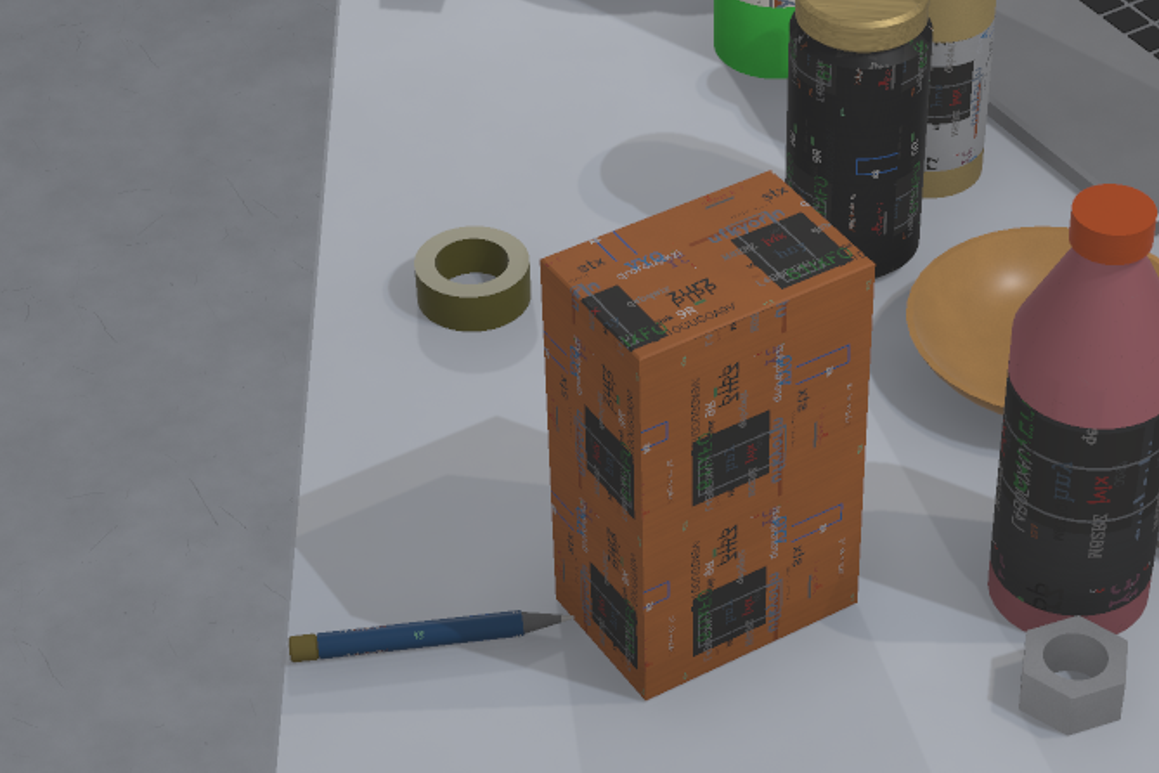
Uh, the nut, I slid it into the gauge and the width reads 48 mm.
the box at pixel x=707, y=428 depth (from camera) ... 1296 mm
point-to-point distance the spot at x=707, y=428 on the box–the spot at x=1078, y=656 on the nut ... 227 mm
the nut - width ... 48 mm
